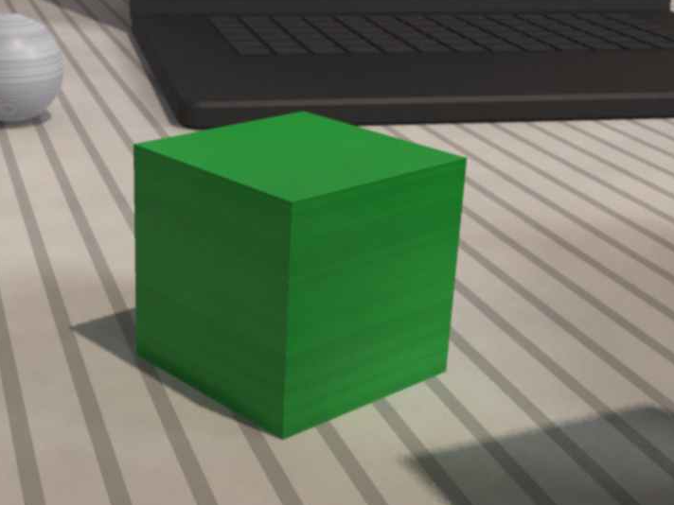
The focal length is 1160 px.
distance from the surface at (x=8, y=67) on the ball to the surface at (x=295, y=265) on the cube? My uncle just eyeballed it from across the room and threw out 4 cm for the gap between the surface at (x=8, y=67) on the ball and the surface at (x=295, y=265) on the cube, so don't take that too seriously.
about 27 cm
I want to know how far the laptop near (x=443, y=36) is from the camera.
about 65 cm
